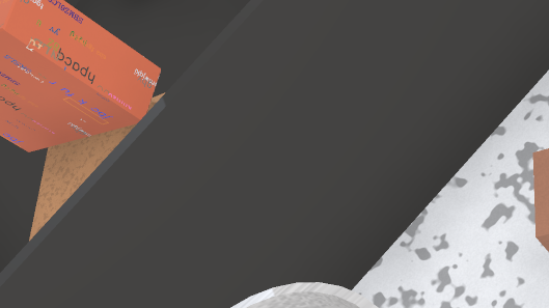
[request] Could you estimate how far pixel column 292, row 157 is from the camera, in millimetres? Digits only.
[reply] 413
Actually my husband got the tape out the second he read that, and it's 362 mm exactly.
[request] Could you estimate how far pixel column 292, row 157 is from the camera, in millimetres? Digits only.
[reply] 362
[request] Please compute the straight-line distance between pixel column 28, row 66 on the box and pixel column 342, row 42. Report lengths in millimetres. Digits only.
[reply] 135
